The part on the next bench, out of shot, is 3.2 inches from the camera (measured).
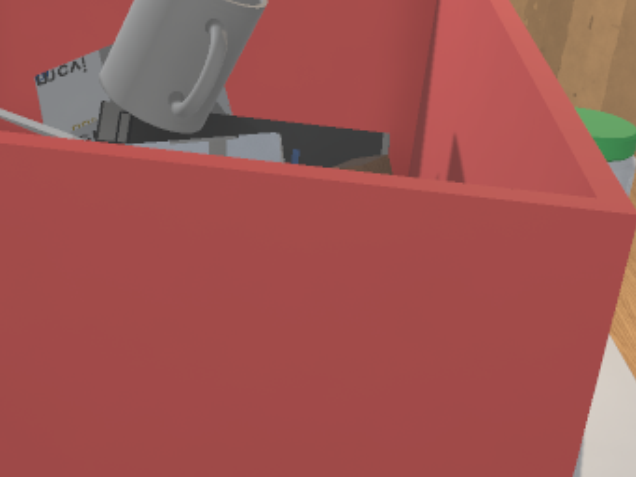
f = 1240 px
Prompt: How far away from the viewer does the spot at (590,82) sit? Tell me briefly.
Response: Close to 164.8 inches.

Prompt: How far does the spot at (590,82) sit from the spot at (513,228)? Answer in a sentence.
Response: They're about 152.8 inches apart.

